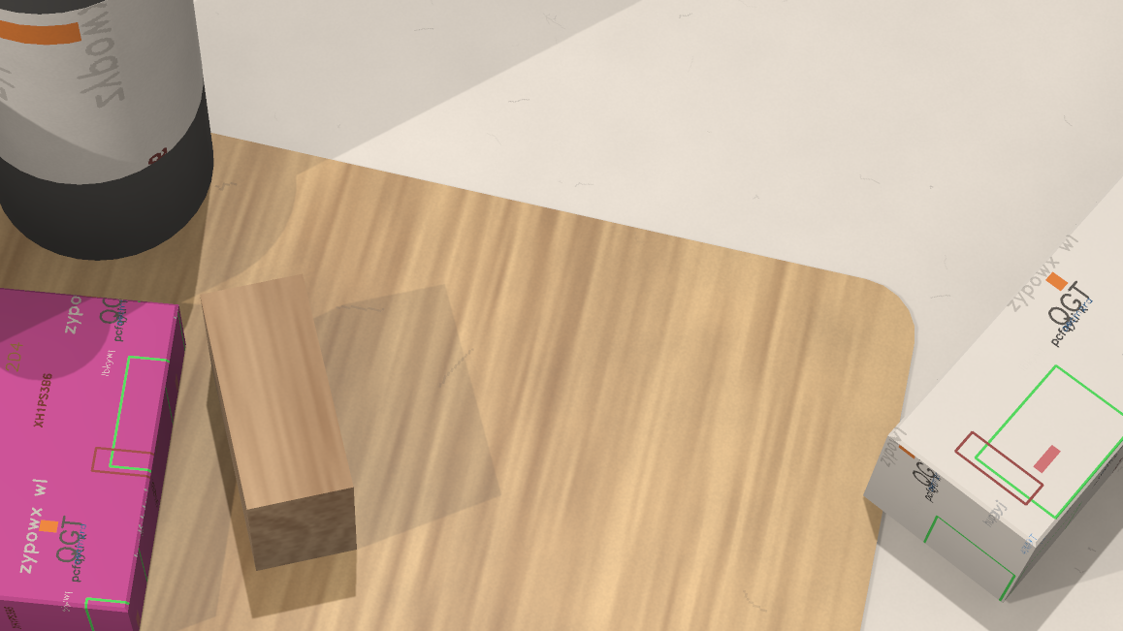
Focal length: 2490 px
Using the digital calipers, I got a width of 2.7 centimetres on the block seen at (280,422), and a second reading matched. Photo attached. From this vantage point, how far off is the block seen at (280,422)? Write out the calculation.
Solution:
Physical span ~ 2.7 cm (as stated)
Endpoints: (226, 433), (335, 409)
Span in the image = sqrt((335 - 226)**2 + (433 - 409)**2) = 112 px
Depth = focal length * physical span / span in the image = 2490 * 2.7 / 112 = 60.0 cm
